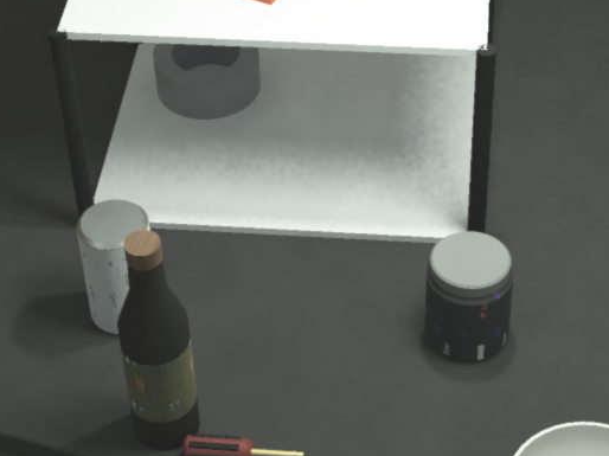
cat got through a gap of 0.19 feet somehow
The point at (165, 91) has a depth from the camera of 5.8 feet.
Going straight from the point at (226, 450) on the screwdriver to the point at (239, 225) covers 1 foot.
